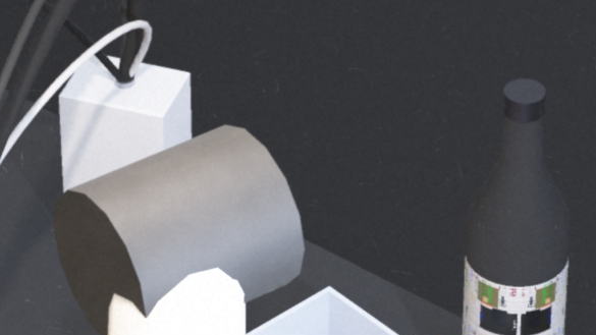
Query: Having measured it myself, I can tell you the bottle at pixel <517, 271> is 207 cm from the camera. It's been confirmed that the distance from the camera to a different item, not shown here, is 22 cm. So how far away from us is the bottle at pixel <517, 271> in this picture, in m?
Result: No need to estimate: it's 2.07 metres.
